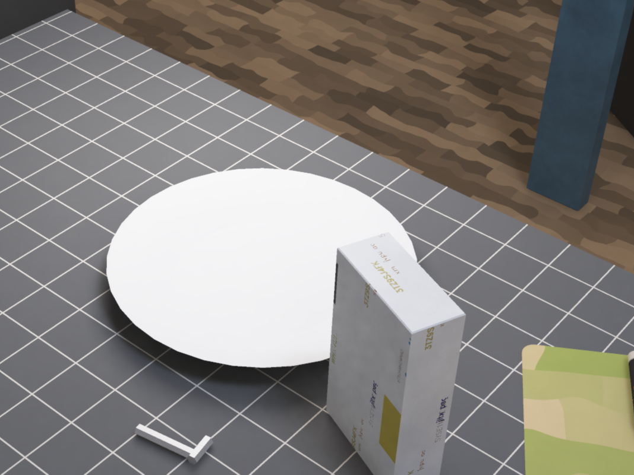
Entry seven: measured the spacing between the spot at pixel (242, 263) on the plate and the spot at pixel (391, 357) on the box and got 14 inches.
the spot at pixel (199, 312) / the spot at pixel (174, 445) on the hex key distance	7 inches.
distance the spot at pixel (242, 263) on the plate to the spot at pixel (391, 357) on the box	14 inches.
